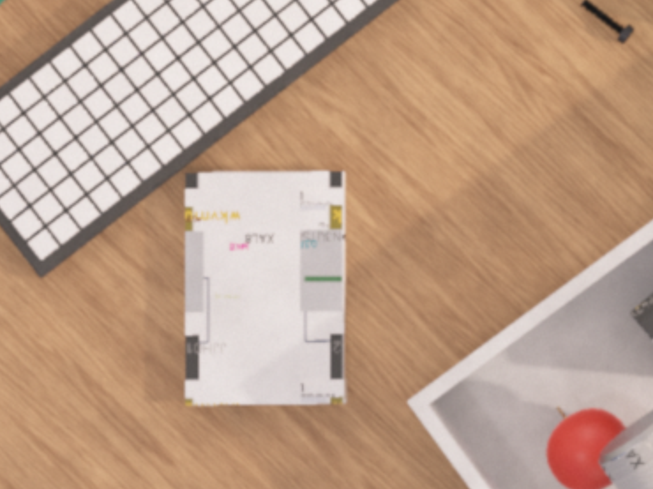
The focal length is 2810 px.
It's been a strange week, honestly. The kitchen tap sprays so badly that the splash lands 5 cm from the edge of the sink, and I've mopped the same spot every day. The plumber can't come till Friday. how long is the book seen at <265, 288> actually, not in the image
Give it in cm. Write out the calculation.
Depth ~ 206.3 cm
Endpoints: (265, 172), (265, 403)
Span in pixels = 403 - 172 = 231 px
Real span = depth * span in pixels / focal length = 206.3 * 231 / 2810 = 17.0 cm
